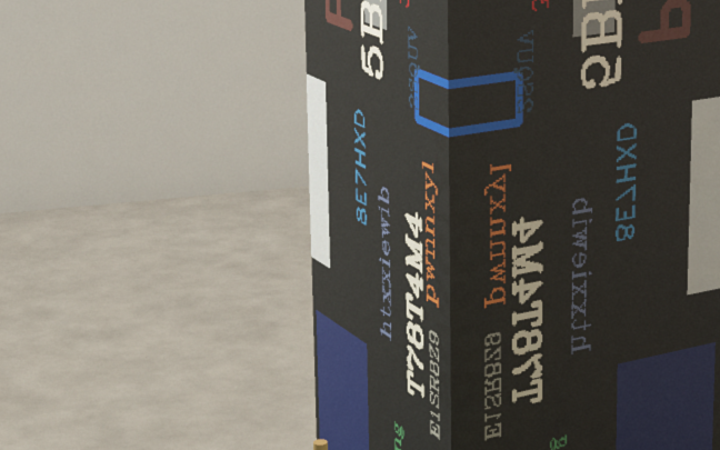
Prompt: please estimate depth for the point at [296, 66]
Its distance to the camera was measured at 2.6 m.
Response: 2.6 m from the camera.

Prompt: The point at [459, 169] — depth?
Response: The depth is 0.318 m.

